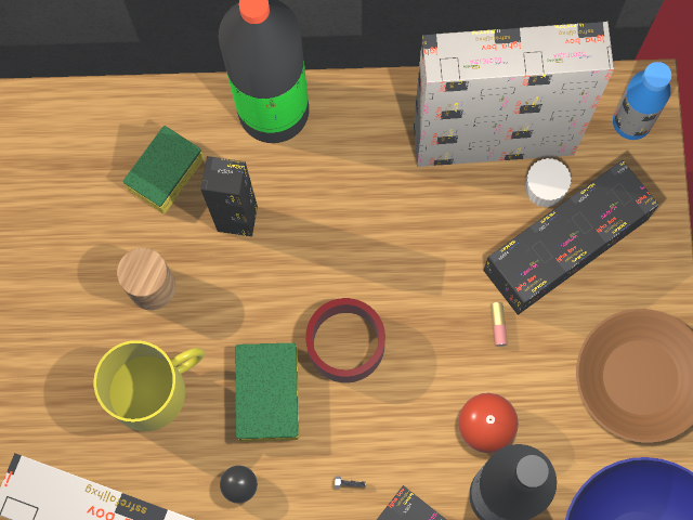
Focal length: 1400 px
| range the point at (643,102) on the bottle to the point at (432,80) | 0.3 m |
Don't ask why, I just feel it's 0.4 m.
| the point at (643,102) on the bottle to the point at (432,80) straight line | 0.3 m |
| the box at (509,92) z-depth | 1.5 m |
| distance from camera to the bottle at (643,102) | 1.6 m |
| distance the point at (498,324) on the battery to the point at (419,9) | 0.5 m |
